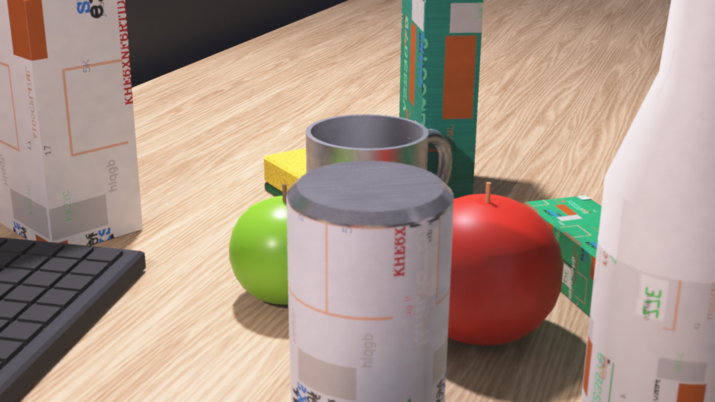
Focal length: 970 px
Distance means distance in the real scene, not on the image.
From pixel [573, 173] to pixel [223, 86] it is 407 millimeters.
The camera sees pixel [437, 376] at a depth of 393 millimeters.
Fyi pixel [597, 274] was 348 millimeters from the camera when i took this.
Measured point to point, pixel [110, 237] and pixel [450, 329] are 258 millimeters apart.
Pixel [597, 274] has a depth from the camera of 348 millimeters.
